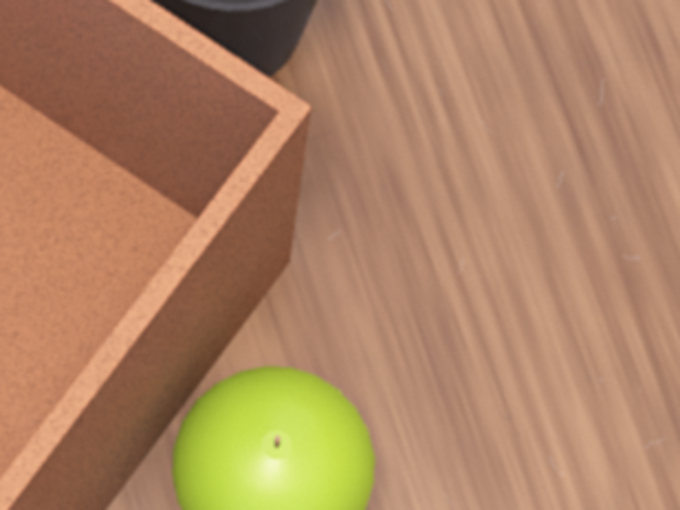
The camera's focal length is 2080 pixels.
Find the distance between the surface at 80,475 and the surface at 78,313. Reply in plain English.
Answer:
Straight line: 0.132 m.
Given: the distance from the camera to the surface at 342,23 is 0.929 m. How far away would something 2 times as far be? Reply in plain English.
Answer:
That comes to 1.858 m.
